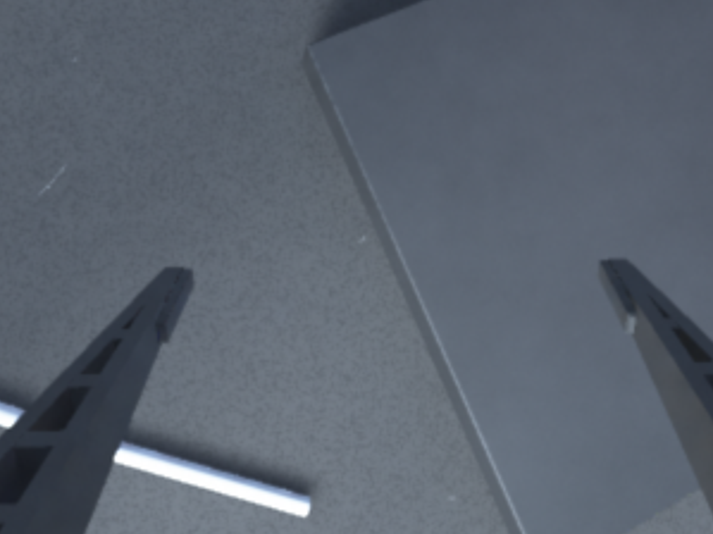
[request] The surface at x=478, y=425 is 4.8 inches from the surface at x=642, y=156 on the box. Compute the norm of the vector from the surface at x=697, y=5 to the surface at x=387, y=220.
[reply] I get 6.2 inches.
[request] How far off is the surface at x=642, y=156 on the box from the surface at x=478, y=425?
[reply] Straight line: 4.8 inches.
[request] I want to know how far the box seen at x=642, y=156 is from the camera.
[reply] It's 11.5 inches away.
